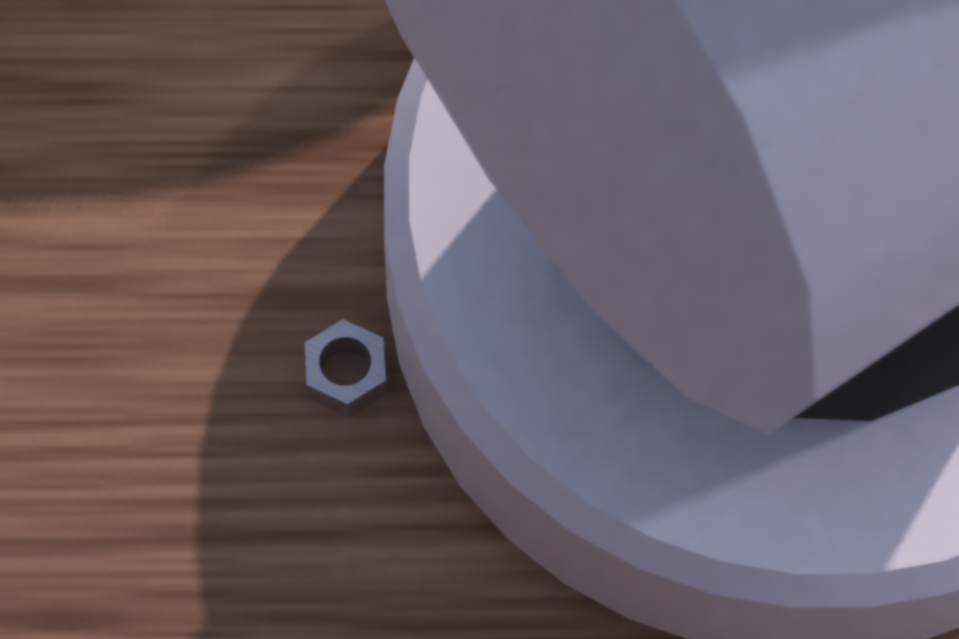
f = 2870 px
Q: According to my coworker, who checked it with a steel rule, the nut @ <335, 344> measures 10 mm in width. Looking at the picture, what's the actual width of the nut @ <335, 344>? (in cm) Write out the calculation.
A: Actual size = 1.0 cm, as given
There's nothing to calculate: the width is 1.0 cm.
